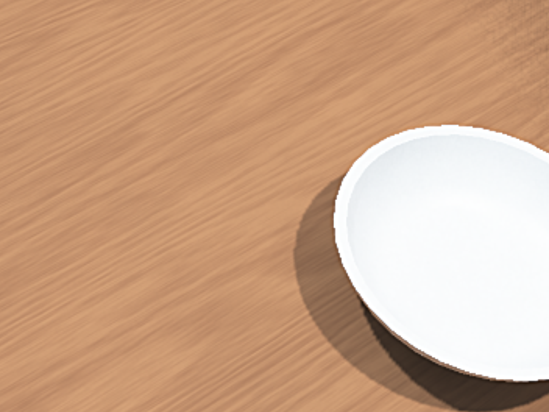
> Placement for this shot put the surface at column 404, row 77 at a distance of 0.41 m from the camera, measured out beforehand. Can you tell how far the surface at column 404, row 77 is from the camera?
0.41 m
